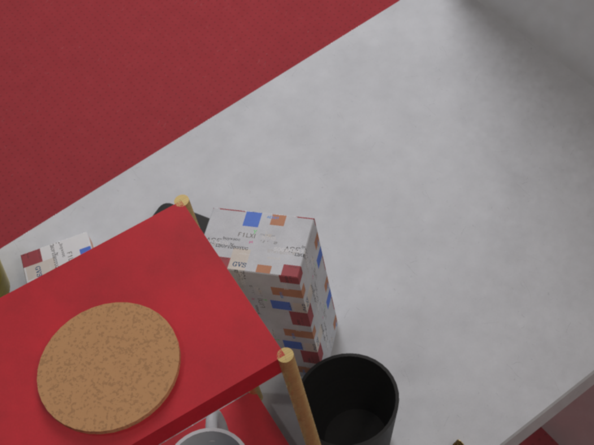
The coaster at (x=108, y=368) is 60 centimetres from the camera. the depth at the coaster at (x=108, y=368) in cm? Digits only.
60
